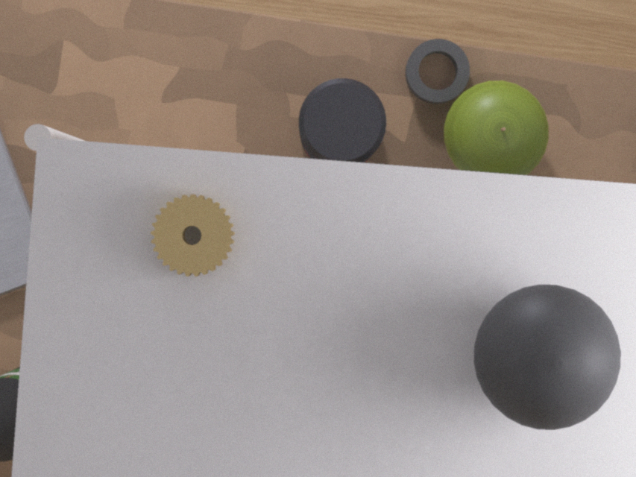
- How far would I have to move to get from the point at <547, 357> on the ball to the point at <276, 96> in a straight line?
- 61.4 cm.
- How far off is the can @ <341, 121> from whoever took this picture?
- 109.1 cm.
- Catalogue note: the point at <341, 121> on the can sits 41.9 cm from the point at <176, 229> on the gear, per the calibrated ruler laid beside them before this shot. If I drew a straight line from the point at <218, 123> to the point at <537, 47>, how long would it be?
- 101.9 cm.
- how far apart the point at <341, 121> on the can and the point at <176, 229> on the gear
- 41.9 cm.
